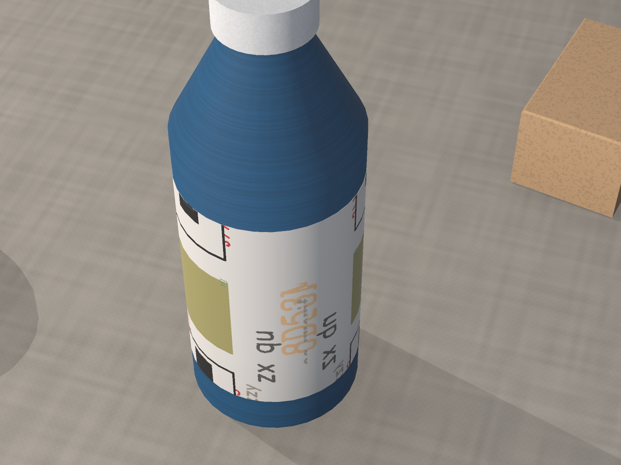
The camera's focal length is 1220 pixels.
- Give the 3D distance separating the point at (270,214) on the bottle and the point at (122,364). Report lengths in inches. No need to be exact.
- 5 inches.
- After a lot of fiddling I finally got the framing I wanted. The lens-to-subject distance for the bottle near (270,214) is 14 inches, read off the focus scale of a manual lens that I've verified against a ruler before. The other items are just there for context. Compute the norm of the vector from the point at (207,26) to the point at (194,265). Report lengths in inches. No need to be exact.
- 9 inches.
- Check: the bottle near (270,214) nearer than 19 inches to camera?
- Yes.
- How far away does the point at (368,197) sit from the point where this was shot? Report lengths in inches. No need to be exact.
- 20 inches.
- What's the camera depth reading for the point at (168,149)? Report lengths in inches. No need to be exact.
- 21 inches.
